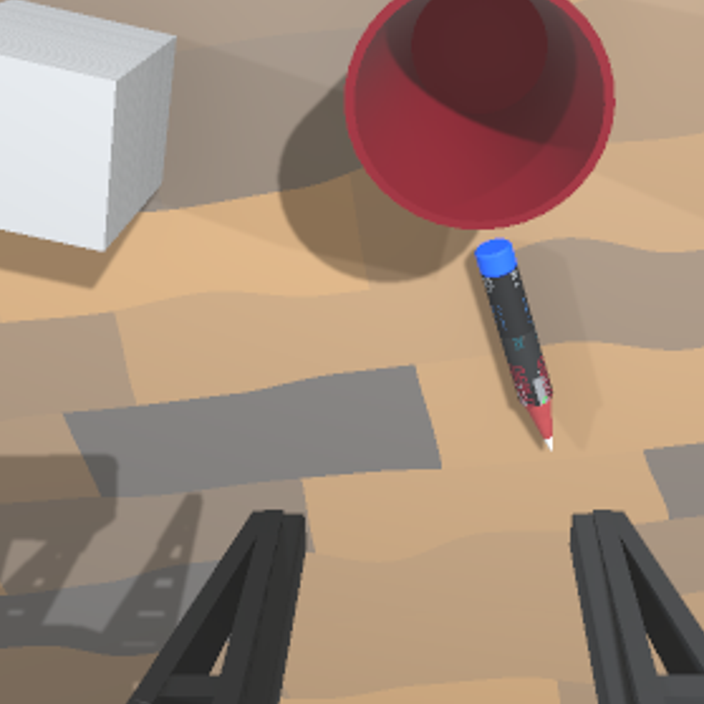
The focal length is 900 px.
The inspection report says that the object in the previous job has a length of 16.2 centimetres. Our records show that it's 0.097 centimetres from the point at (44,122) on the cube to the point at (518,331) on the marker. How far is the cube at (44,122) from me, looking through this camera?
around 29.6 centimetres
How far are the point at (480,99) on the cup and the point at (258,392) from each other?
around 17.2 centimetres
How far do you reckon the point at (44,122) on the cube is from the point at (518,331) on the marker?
0.097 centimetres can't be right. It looks like about 19.7 centimetres.
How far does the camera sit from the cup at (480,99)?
around 33 centimetres
